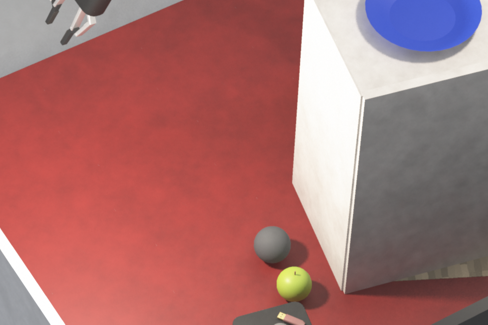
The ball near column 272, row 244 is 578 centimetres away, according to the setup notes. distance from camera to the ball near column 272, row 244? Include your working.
Distance: about 578.0 cm (your figure)
No estimate is needed, so the answer is 578.0 cm.
